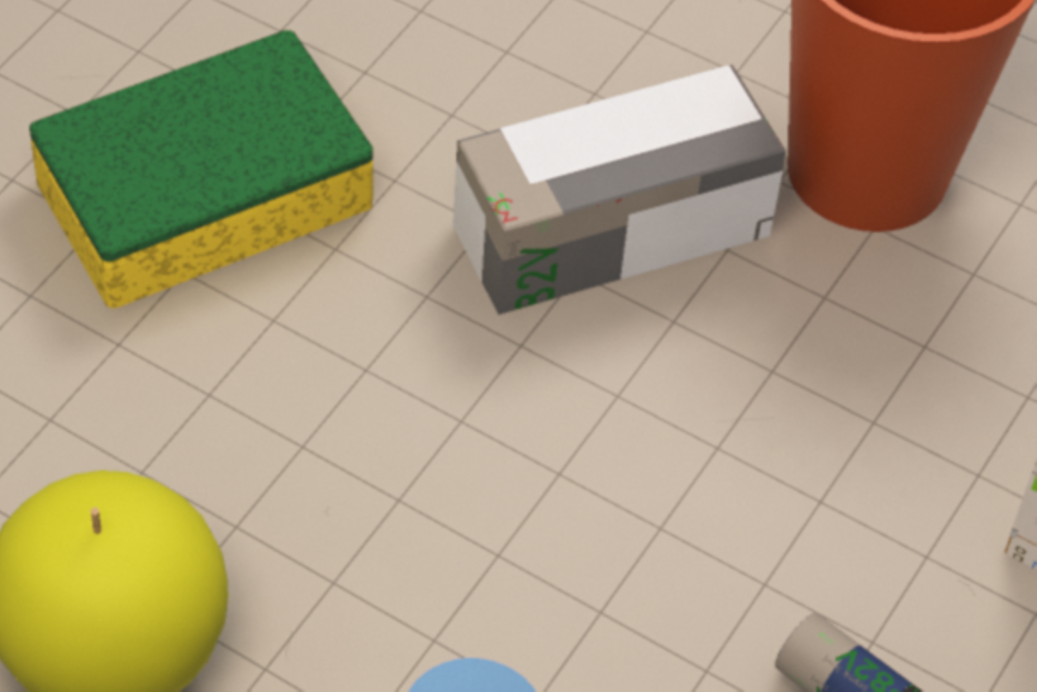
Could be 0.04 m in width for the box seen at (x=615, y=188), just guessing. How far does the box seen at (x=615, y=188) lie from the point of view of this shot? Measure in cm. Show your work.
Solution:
Actual size ≈ 6.0 cm
Opposite edges: (595, 103), (643, 272)
Size in the image = sqrt((643 - 595)^2 + (272 - 103)^2) = 176 px
Focal length ≈ 2680 px
Distance = focal length * actual size / size in the image = 2680 * 6.0 / 176 = 91.4 cm
